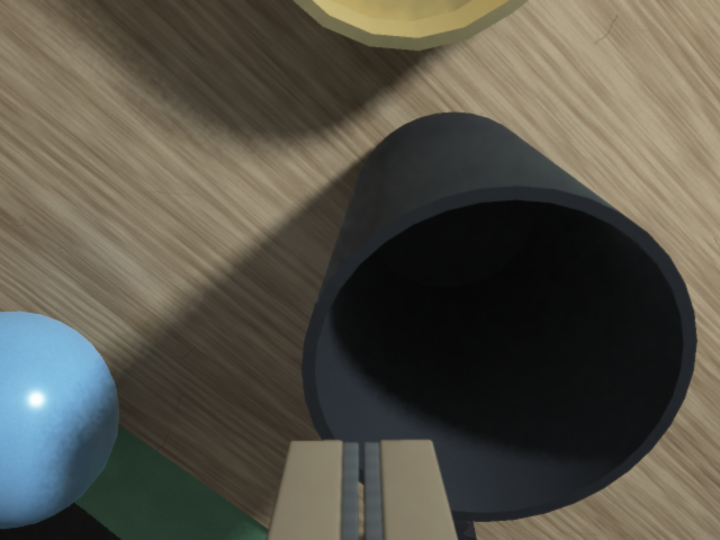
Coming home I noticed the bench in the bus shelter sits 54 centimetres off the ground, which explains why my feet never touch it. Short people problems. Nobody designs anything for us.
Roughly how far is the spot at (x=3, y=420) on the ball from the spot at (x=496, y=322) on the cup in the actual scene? About 14.6 centimetres apart.
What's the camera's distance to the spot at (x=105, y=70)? Around 26.1 centimetres.
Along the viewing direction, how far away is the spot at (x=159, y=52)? It's about 25.9 centimetres away.
